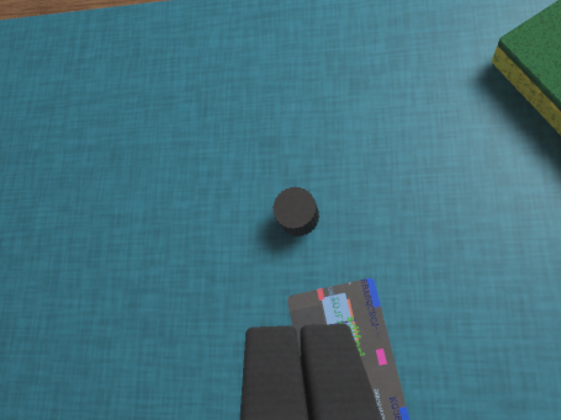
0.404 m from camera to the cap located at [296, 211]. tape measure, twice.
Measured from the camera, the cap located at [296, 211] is 0.404 m away.
